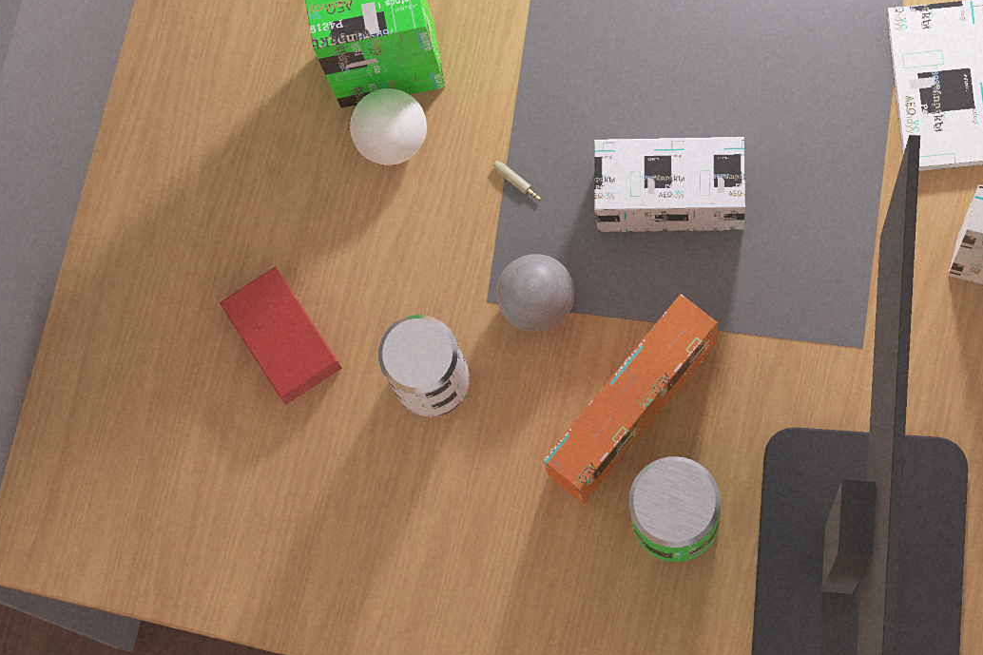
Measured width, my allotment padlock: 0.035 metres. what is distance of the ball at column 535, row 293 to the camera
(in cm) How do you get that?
Physical size ≈ 6.5 cm
Endpoints: (496, 292), (573, 292)
Size in the image = 573 − 496 = 77 px
Focal length ≈ 2650 px
Depth = focal length × physical size / size in the image = 2650 × 6.5 / 77 = 223.7 cm
